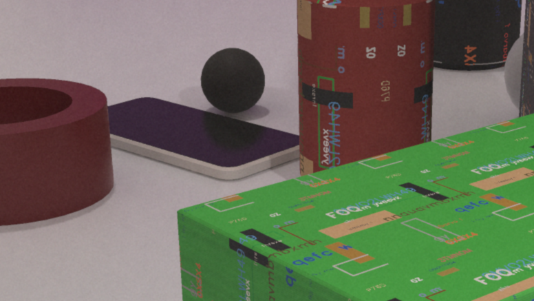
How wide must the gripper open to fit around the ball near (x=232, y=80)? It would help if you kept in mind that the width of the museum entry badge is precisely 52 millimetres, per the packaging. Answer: Roughly 41 millimetres
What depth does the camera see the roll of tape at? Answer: Roughly 584 millimetres
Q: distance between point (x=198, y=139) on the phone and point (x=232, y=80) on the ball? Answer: Roughly 71 millimetres
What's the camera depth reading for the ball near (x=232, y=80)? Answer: Roughly 759 millimetres
